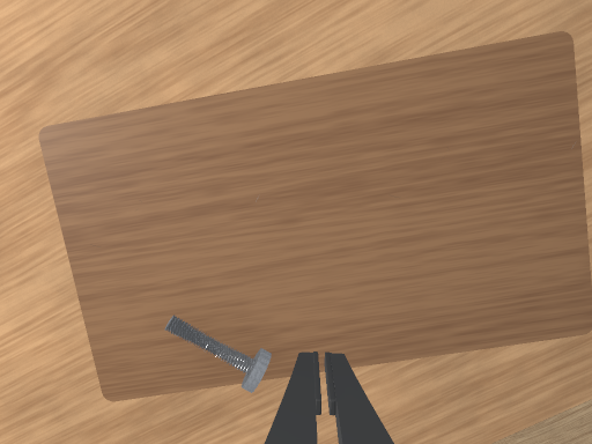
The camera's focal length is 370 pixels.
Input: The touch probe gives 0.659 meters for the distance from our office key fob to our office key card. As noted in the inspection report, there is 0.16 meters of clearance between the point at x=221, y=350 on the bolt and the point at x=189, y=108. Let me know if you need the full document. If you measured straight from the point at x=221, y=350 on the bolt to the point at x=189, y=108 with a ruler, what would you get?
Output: 0.16 meters.
